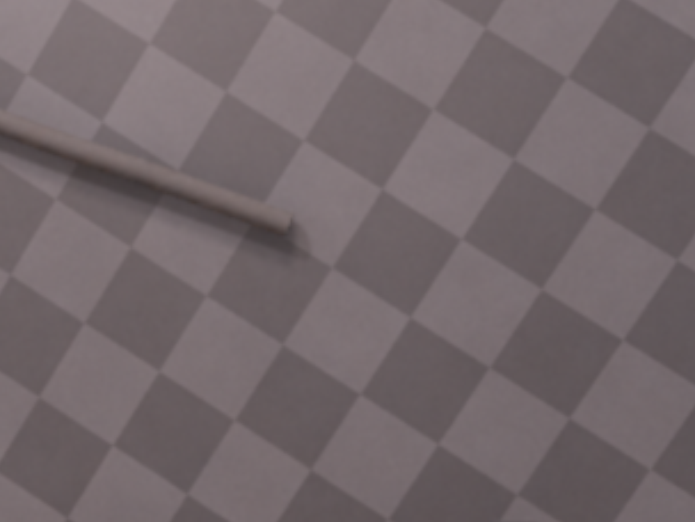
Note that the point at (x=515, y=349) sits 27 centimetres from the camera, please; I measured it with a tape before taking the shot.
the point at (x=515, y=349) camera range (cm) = 27
